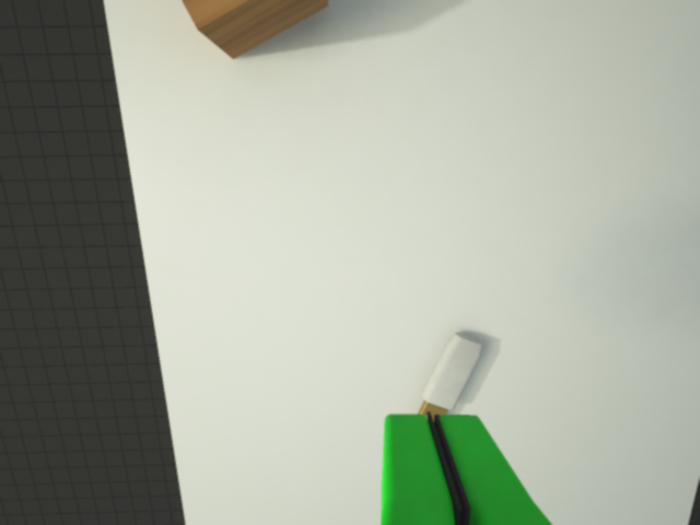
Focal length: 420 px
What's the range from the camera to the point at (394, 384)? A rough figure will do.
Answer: 21 cm
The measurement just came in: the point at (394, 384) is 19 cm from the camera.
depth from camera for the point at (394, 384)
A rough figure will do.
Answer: 19 cm
